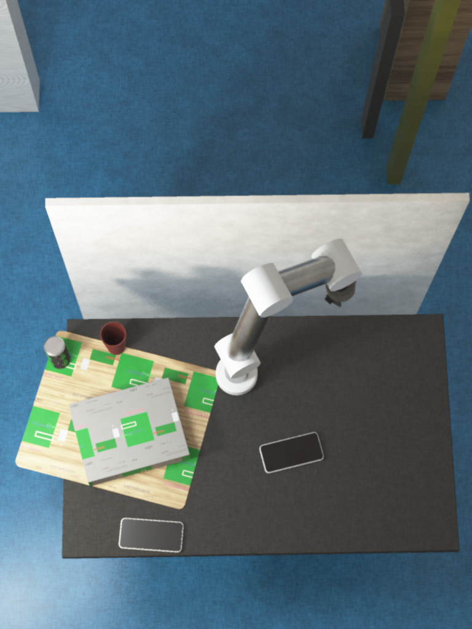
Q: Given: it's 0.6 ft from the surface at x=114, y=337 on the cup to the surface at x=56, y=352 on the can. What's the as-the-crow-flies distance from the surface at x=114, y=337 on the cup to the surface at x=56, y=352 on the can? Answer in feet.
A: 0.6
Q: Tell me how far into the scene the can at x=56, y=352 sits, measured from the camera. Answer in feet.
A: 10.2
